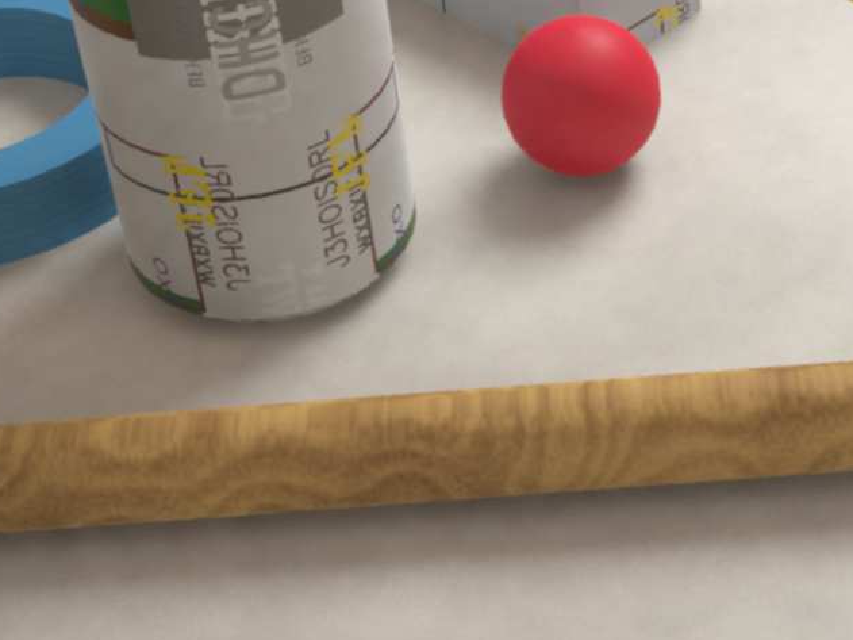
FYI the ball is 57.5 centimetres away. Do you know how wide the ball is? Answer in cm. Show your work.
Depth ≈ 57.5 cm (given)
Opposite edges: (502, 95), (660, 95)
Span in the image = 660 - 502 = 158 px
Focal length ≈ 2480 px
Real span = depth · span in the image / focal length = 57.5 · 158 / 2480 = 3.7 cm
